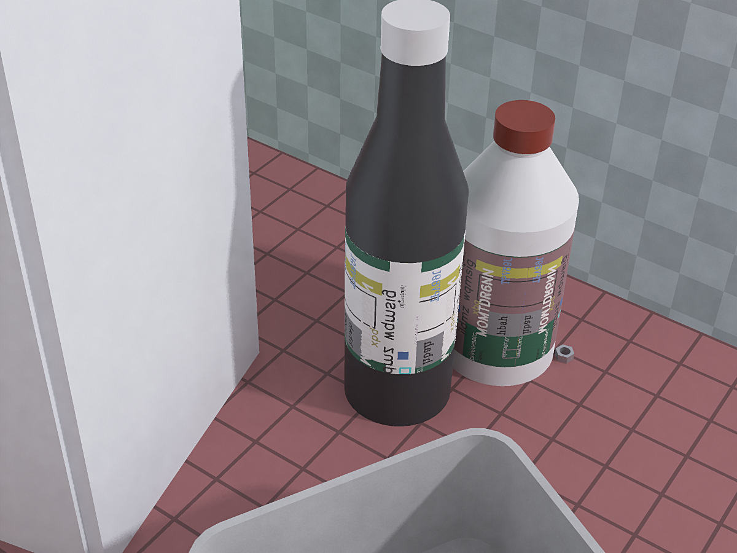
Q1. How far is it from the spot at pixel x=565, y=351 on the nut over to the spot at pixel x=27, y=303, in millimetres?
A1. ~339 millimeters.

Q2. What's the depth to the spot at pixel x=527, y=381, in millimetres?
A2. ~663 millimeters.

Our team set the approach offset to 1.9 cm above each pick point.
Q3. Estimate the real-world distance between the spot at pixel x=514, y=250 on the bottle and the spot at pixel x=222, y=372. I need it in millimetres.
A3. ~170 millimeters.

